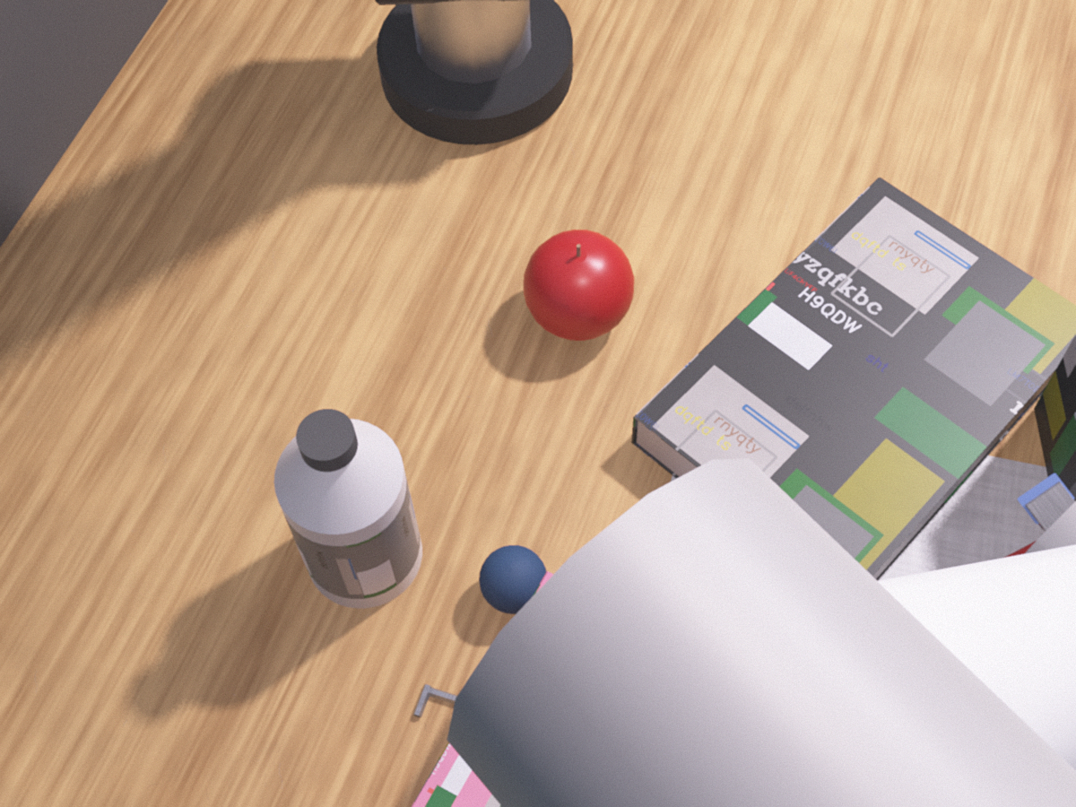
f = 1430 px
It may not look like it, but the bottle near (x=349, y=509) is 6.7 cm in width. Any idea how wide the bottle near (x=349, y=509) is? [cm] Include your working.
True size ≈ 6.7 cm (given)
There's nothing to calculate: the width is 6.7 cm.
